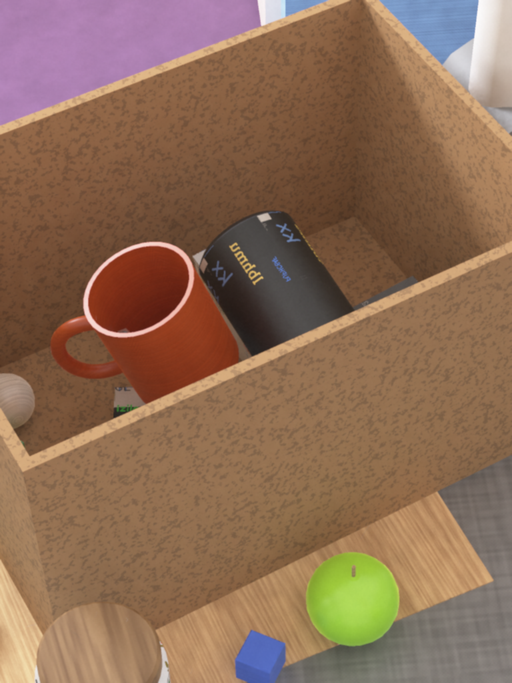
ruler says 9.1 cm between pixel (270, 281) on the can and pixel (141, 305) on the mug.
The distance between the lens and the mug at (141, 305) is 120.3 cm.
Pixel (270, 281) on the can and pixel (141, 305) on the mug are 9.1 cm apart.
